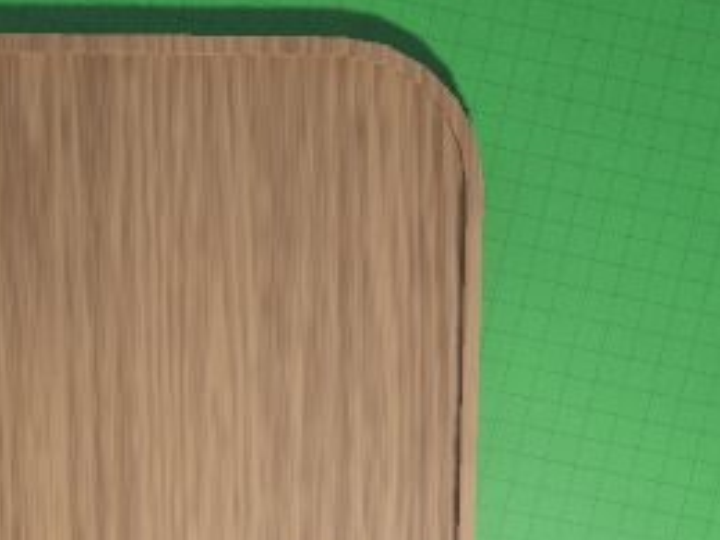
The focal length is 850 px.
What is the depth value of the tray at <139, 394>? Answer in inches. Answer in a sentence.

The tray at <139, 394> sits 13.3 inches from the camera.

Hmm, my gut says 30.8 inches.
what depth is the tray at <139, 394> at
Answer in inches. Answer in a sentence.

The tray at <139, 394> sits 13.3 inches from the camera.

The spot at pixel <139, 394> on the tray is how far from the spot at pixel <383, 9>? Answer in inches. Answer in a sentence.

The direct distance between the spot at pixel <139, 394> on the tray and the spot at pixel <383, 9> works out to 7 inches.

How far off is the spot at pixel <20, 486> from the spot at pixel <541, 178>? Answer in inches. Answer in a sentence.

Going straight from the spot at pixel <541, 178> to the spot at pixel <20, 486> covers 9.5 inches.

